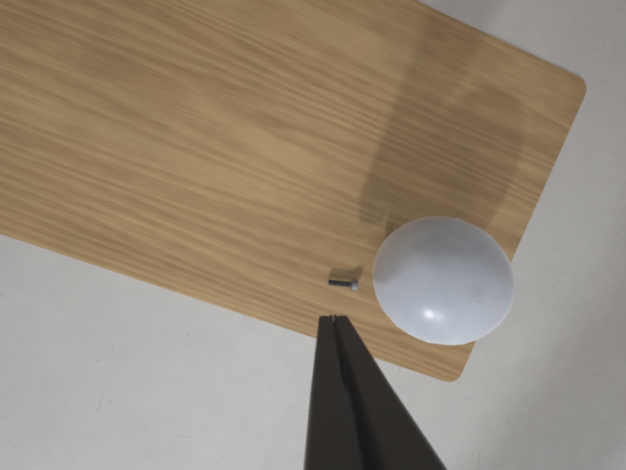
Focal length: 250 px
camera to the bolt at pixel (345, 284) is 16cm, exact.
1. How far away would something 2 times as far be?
32cm
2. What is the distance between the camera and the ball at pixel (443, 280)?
10.3cm
